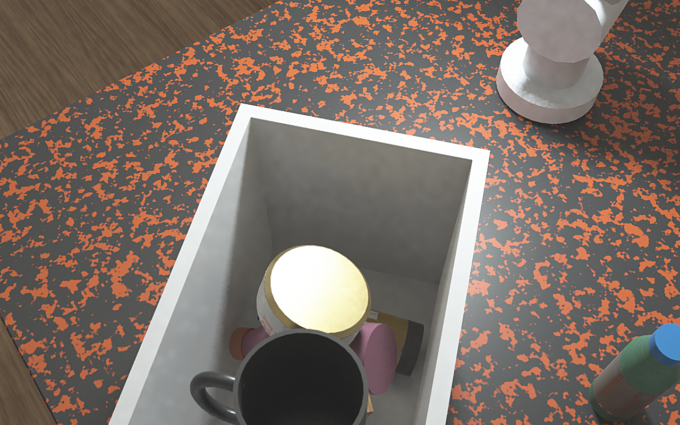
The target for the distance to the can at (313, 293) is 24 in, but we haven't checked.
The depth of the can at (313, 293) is 20.8 in.
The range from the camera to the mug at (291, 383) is 19.6 in.
